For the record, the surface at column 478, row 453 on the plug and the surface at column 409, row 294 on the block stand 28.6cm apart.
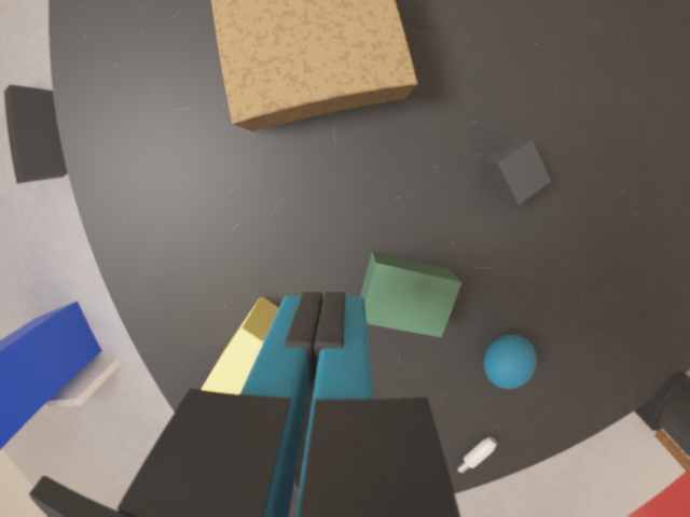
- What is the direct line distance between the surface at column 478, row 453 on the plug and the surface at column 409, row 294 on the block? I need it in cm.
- 28.6cm
